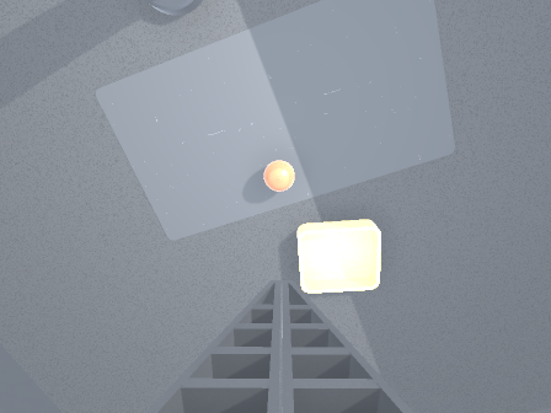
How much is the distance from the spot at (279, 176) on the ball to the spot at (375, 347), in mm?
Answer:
369
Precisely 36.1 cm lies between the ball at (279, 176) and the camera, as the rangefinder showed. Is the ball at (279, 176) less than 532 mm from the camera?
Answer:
yes
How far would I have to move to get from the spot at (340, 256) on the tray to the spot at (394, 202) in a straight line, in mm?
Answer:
117
